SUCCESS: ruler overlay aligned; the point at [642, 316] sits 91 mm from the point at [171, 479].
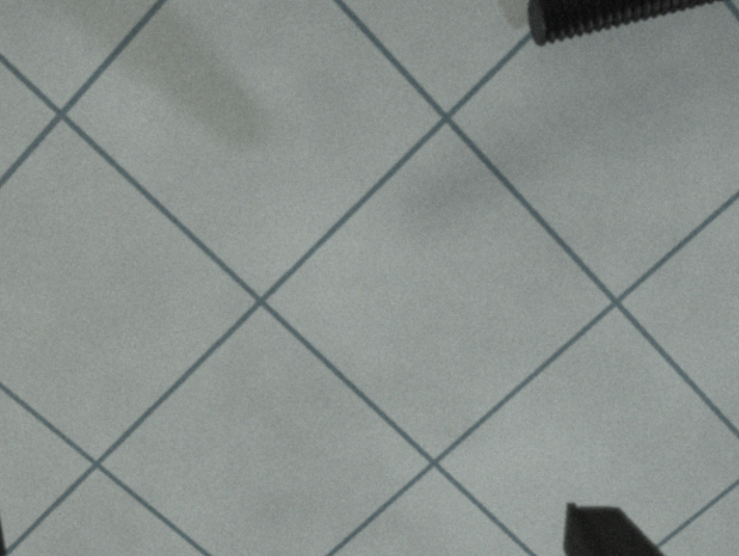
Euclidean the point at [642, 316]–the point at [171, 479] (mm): 91
